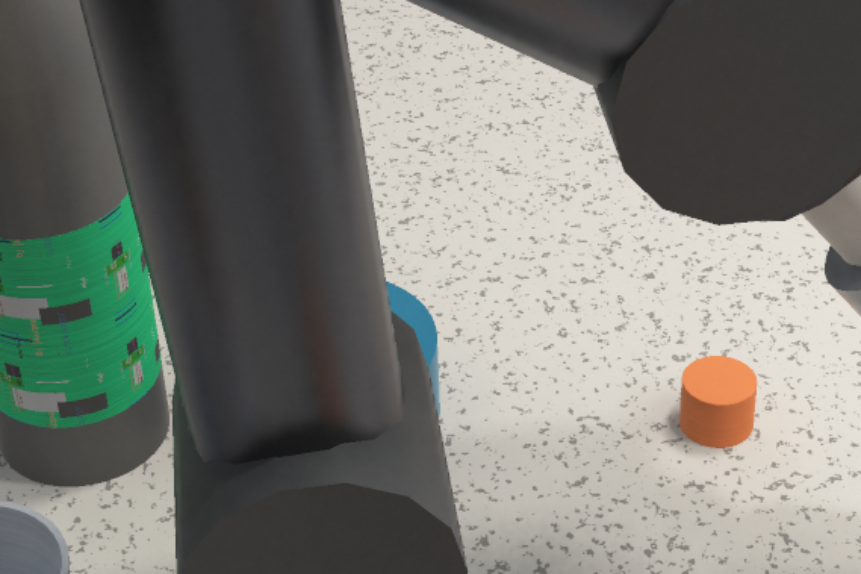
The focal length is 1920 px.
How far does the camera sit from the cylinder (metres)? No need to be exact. Approx. 0.97 metres.
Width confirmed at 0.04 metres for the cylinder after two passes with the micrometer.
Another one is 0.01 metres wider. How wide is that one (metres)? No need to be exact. 0.05 metres.
